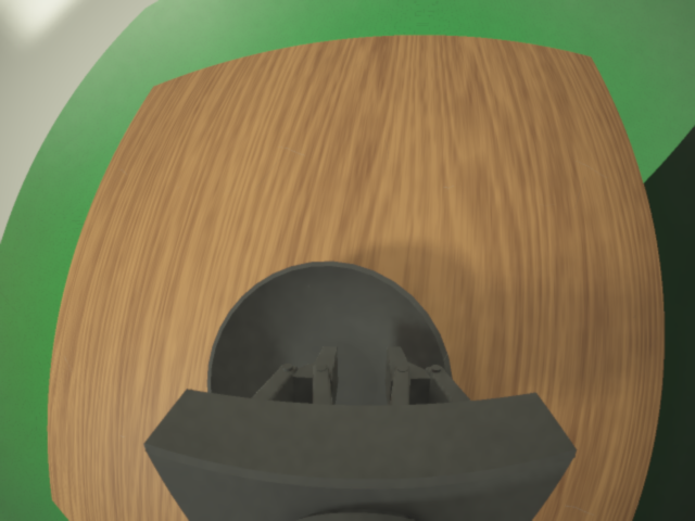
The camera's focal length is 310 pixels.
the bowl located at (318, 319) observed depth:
206mm
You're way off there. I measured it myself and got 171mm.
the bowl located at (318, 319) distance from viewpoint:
171mm
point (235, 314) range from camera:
154mm
